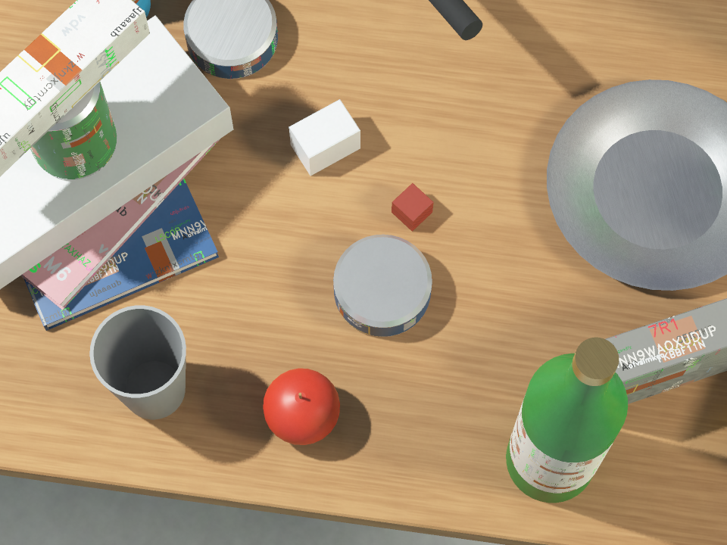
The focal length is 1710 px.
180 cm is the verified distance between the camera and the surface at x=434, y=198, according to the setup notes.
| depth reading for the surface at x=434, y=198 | 180 cm |
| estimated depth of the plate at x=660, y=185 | 180 cm |
